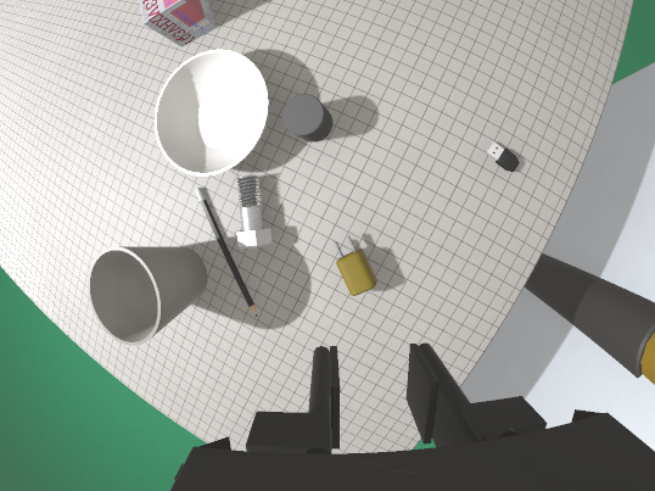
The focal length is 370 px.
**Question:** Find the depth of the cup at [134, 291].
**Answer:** Around 33.9 cm.

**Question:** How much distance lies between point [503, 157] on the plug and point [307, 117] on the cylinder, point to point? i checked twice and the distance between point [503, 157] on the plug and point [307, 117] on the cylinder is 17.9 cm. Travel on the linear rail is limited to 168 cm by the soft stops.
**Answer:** It comes to 17.9 cm.

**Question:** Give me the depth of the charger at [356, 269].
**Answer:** That's 32.5 cm.

